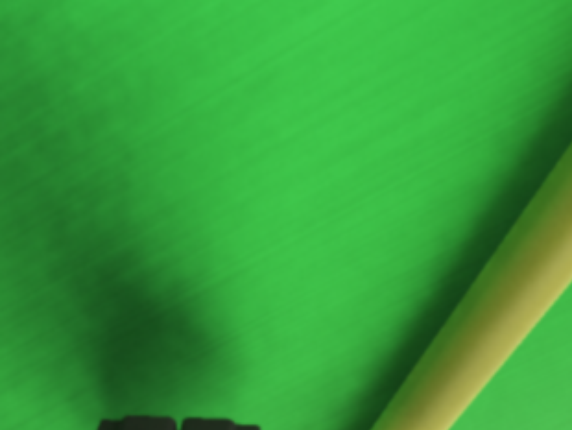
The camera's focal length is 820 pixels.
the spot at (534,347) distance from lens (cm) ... 12.8
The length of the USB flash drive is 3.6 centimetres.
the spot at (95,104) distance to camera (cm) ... 7.5
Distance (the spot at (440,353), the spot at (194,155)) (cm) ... 4.9
